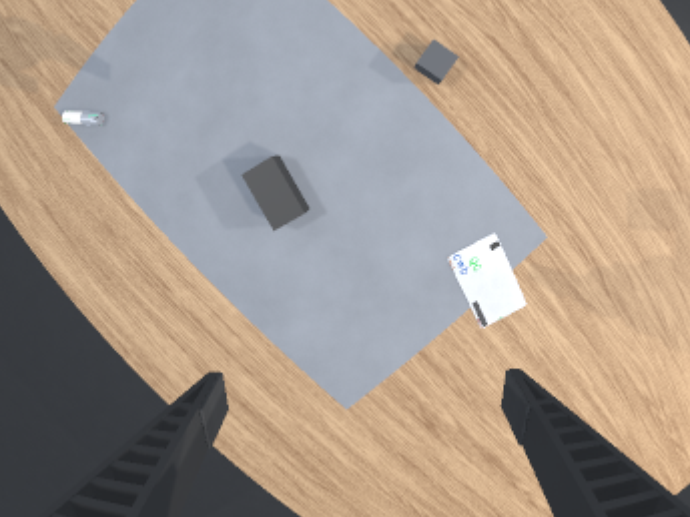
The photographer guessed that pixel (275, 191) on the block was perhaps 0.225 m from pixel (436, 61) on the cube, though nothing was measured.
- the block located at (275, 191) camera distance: 0.394 m
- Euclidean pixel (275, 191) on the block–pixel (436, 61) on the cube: 0.183 m
